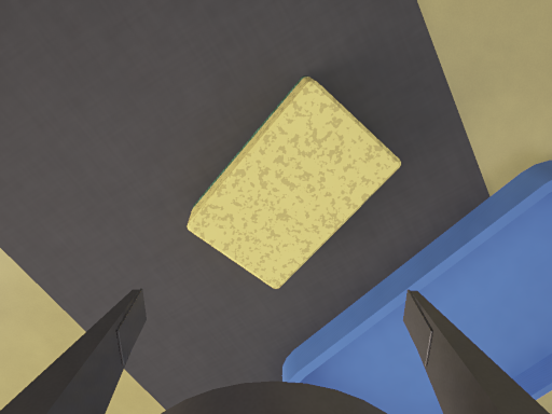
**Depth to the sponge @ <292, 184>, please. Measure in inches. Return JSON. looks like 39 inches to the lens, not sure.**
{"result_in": 8.9}

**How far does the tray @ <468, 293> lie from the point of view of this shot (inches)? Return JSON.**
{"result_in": 11.8}

